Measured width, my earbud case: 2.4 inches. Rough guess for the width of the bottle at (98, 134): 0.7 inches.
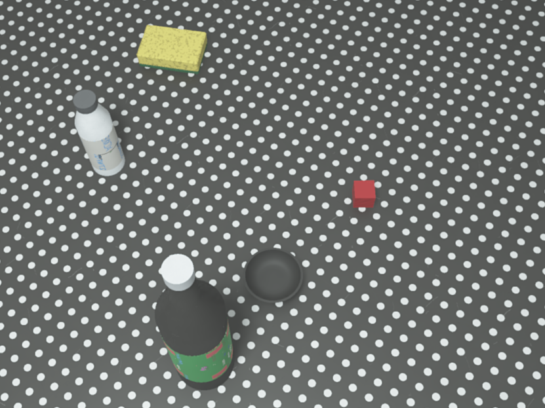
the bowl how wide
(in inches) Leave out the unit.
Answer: 3.1
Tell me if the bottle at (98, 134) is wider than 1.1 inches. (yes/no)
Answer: Yes.
